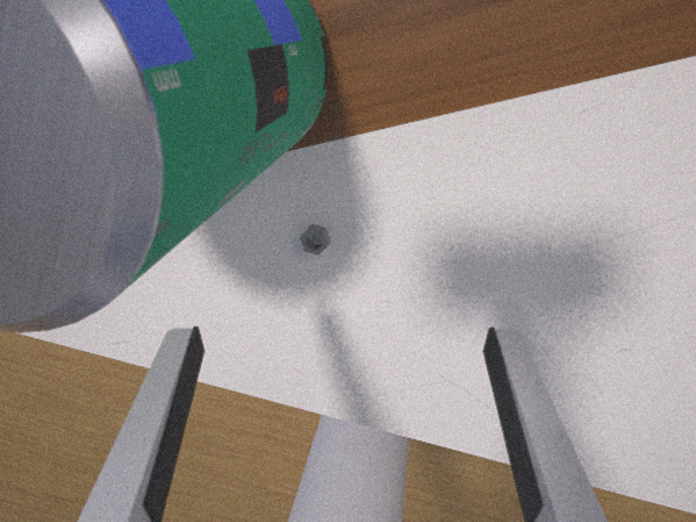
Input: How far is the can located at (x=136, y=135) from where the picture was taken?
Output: The z-distance from the camera to the can located at (x=136, y=135) is 6.8 cm.
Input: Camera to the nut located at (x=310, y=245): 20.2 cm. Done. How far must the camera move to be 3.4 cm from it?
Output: That comes to 16.8 cm.
